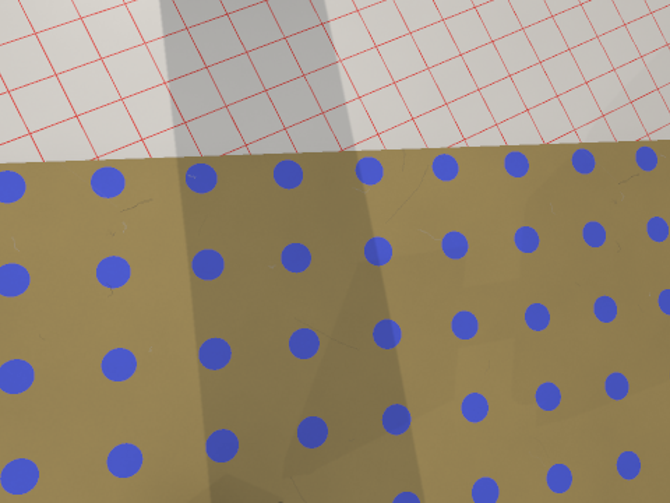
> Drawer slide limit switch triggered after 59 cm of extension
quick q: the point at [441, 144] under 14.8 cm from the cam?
no
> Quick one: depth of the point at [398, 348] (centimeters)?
20.4
